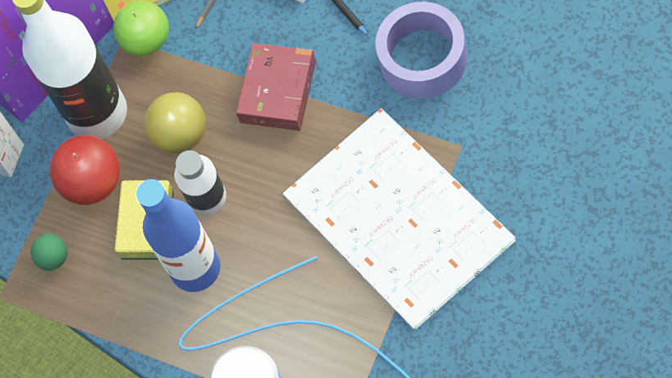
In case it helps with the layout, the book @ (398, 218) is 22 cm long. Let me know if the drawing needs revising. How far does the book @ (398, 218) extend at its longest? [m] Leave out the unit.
0.22
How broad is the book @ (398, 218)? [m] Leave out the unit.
0.15
